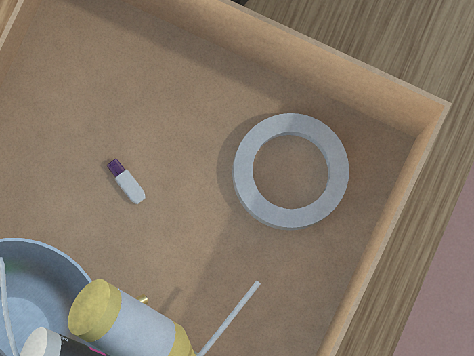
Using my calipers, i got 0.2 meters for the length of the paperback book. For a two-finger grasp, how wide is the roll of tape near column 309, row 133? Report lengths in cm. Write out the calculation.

Distance ≈ 321.7 cm
Opposite edges: (249, 212), (331, 130)
Span in pixels = sqrt((331 - 249)^2 + (212 - 130)^2) = 116 px
Focal length ≈ 3310 px
Actual span = distance * span in pixels / focal length = 321.7 * 116 / 3310 = 11.3 cm
